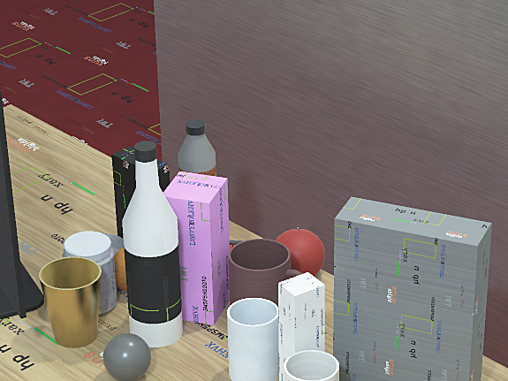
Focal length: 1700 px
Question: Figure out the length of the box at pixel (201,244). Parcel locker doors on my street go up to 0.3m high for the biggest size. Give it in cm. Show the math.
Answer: Depth ≈ 241.7 cm
Edges: (195, 174), (199, 322)
Size in the image = √((199 - 195)² + (322 - 174)²) = 148 px
Physical size = depth × size in the image / focal length = 241.7 × 148 / 1700 = 21.0 cm
